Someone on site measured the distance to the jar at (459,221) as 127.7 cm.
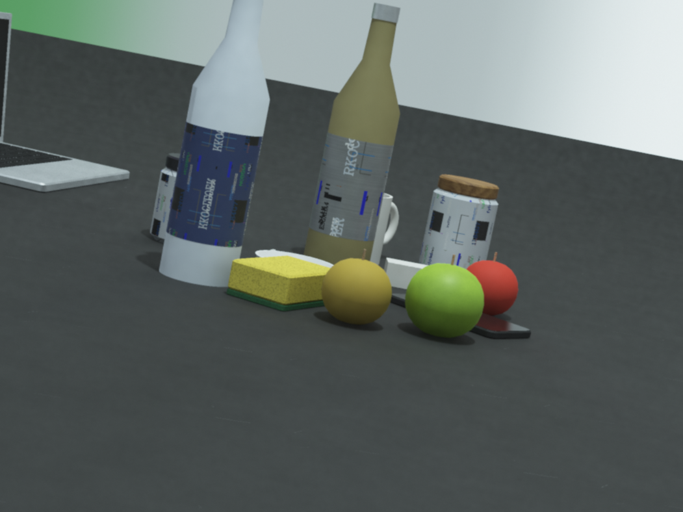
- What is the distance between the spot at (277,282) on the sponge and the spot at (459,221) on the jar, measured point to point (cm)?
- 26.9 cm
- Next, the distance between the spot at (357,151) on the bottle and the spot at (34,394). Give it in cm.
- I get 56.4 cm.
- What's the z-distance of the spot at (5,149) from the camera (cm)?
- 155.9 cm.
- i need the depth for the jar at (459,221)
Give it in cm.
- It's 127.7 cm, as stated.
